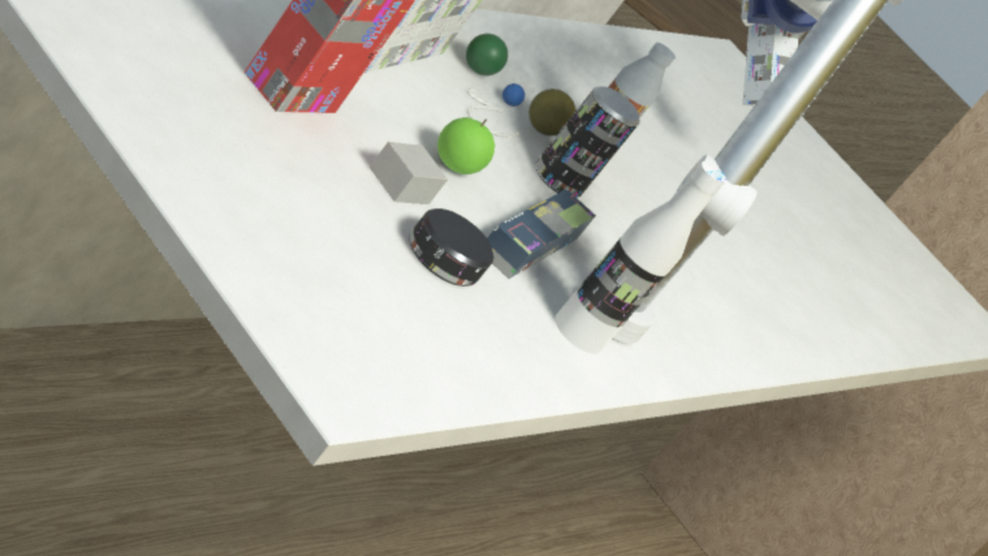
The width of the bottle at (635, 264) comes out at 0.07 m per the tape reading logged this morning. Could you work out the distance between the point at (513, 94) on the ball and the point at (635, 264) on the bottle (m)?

0.55

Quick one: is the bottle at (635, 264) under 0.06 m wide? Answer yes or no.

no

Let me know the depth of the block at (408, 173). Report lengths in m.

2.52

